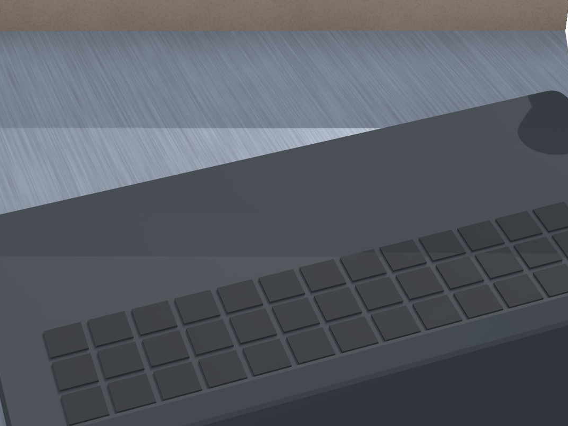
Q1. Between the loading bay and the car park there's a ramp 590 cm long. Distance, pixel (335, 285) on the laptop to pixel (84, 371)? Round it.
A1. Around 11 cm, point to point.

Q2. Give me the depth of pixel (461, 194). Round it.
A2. Estimated at 62 cm.

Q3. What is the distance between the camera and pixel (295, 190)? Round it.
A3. Maybe 63 cm.

